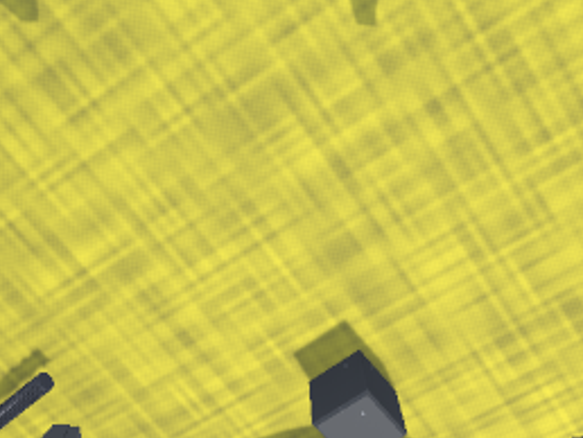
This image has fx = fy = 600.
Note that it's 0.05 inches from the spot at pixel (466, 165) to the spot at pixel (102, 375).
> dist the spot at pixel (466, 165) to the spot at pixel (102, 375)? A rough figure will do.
It looks closer to 6 inches, so I'd double-check that 0.05 inches.
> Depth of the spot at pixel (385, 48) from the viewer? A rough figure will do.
8 inches
